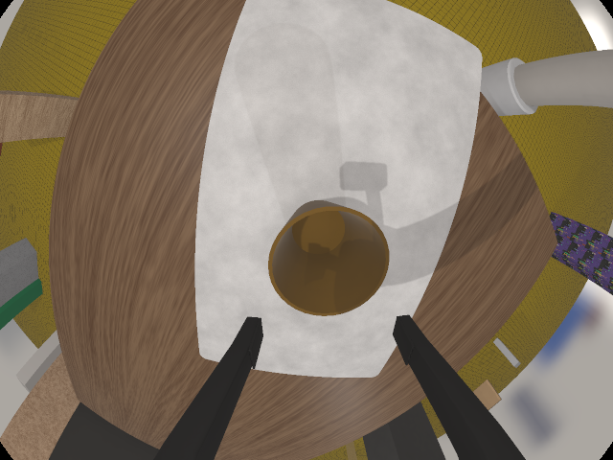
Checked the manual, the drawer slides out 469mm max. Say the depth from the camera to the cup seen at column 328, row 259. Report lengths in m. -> 0.25 metres
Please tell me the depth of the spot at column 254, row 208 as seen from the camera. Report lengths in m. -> 0.246 metres
